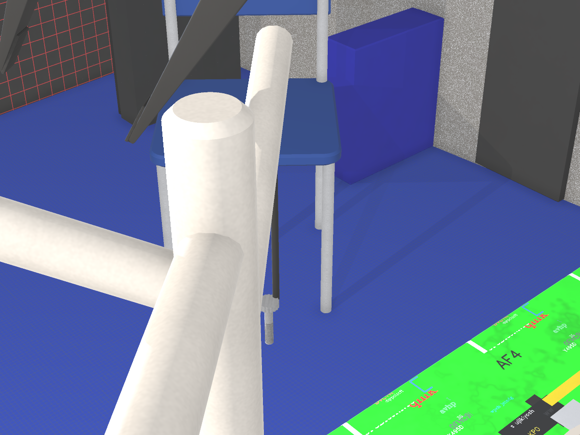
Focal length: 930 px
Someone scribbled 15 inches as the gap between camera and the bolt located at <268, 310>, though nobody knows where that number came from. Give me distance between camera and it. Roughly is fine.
about 12 inches
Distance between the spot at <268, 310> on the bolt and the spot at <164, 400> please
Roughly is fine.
about 7 inches
